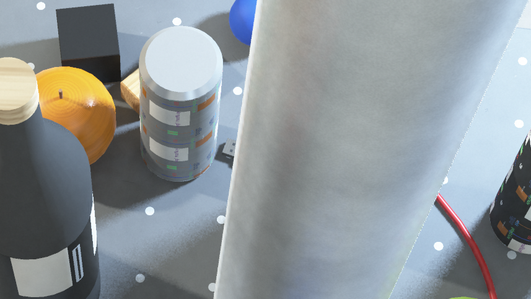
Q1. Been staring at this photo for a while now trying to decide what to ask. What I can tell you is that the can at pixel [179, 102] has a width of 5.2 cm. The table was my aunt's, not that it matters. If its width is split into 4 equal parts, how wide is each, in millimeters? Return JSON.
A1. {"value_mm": 13}

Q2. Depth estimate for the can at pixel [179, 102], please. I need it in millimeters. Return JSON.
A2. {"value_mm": 1000}

